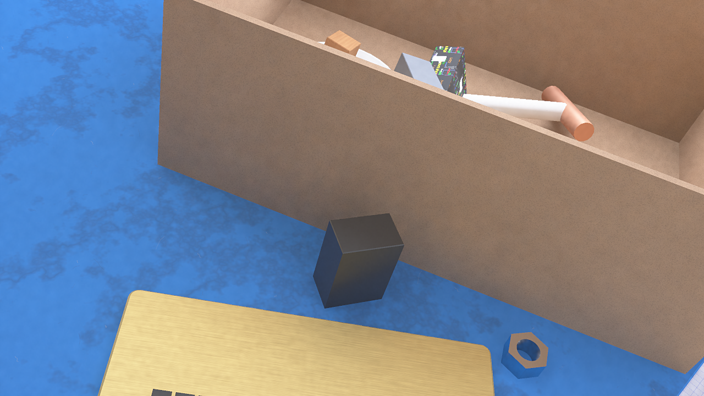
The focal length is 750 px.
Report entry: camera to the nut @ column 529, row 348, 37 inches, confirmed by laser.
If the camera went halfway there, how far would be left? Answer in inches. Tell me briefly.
Going by the figure you gave, it's 18.5 inches.

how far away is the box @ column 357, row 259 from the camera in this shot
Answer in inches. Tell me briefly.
Measured from the camera, the box @ column 357, row 259 is 34.1 inches away.

